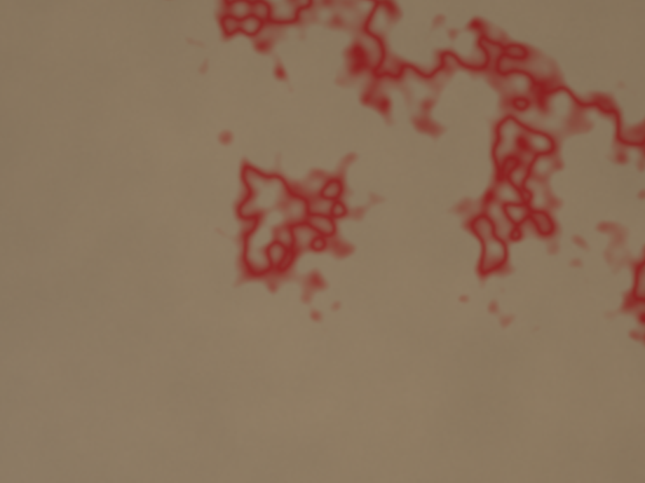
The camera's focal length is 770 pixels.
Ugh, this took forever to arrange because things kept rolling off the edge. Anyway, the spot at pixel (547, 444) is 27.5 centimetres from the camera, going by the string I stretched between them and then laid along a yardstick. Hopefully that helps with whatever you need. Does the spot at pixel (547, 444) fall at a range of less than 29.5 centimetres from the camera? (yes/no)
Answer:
yes
